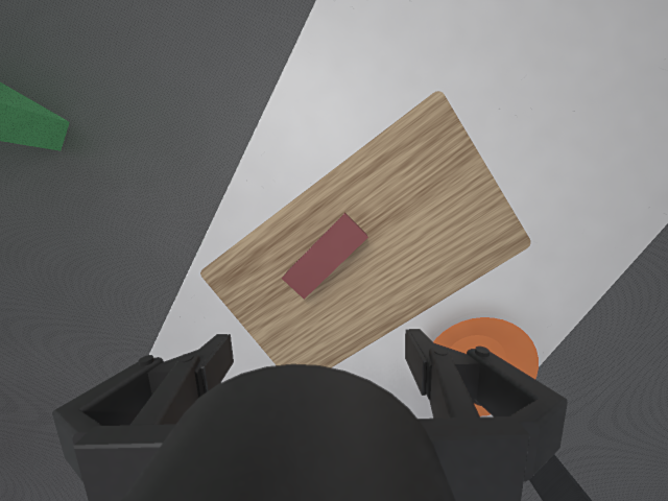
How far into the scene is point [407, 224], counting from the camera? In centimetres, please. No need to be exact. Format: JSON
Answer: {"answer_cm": 35}
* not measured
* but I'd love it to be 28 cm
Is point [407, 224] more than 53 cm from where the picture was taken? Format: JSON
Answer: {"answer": false}
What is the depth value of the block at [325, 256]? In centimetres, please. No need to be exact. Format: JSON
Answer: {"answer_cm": 33}
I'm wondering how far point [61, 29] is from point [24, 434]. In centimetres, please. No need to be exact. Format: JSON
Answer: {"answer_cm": 214}
